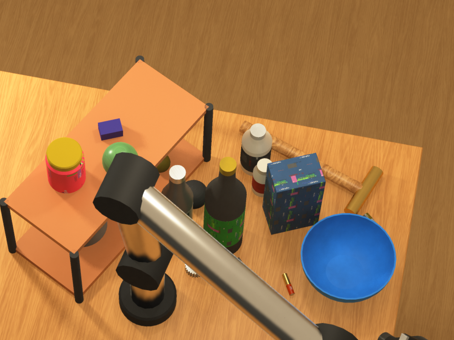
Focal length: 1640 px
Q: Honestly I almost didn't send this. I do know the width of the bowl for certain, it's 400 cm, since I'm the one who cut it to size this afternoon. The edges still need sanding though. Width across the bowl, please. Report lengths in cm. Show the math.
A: 400 cm can't be right, so I'll go by the picture.
Distance from the camera: about 306.8 cm
Endpoints: (301, 258), (395, 258)
Size in the image = 395 - 301 = 94 px
True size = distance from the camera * size in the image / focal length = 306.8 * 94 / 1640 = 17.6 cm
